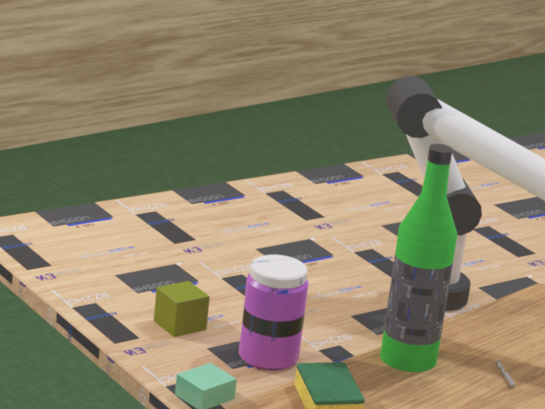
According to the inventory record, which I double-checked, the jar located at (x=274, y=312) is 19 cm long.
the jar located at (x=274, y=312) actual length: 19 cm.
